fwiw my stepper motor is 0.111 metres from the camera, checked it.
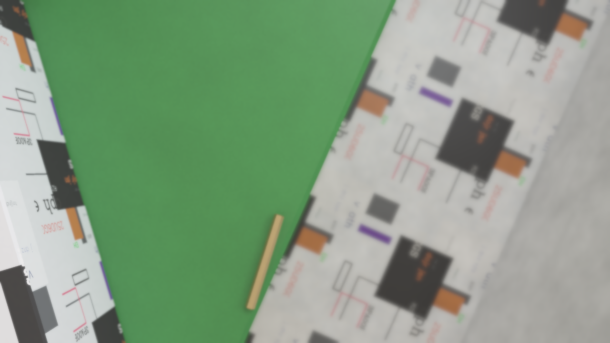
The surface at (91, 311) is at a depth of 0.199 metres.
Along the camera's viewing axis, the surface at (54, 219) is 0.192 metres out.
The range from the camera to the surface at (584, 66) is 0.934 metres.
